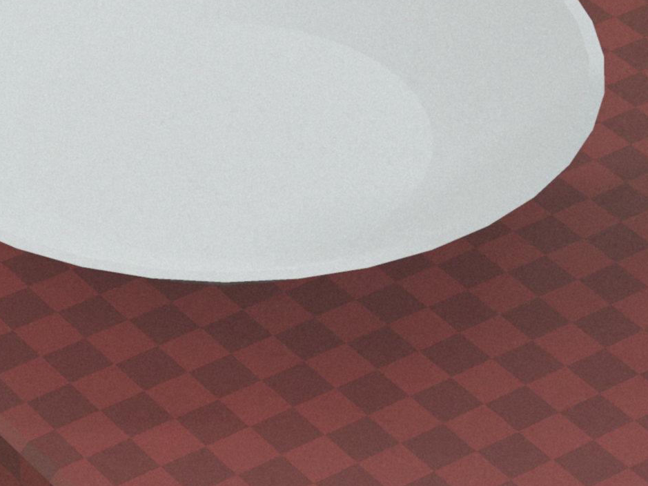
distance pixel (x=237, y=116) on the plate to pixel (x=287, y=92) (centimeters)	1.4
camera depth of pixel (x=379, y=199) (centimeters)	67.7
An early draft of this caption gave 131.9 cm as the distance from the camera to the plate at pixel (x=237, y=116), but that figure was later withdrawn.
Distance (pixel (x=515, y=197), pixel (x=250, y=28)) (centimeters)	10.4
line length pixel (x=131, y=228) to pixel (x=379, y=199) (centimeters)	5
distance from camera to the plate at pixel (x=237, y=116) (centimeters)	70
